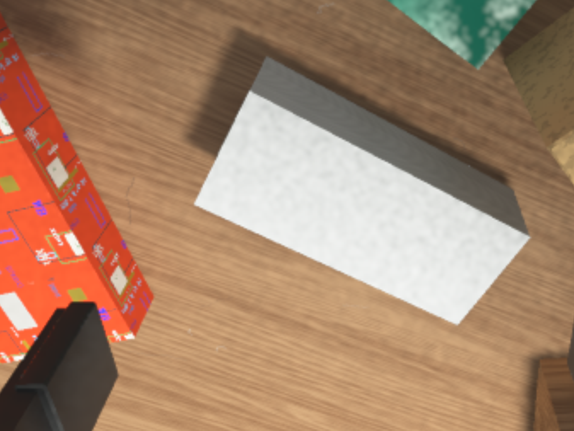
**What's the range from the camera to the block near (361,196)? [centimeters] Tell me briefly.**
Estimated at 22.5 cm.

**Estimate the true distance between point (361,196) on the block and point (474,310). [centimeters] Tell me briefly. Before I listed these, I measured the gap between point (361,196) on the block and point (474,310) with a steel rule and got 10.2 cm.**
Straight line: 10.2 cm.

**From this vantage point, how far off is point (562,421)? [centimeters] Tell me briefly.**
Depth: 26.7 cm.

